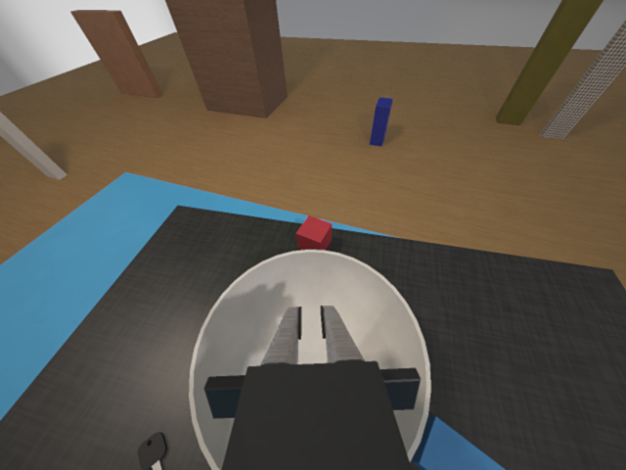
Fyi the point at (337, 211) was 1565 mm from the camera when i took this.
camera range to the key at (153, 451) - 229 mm
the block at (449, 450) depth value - 202 mm
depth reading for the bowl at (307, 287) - 300 mm
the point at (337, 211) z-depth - 1565 mm
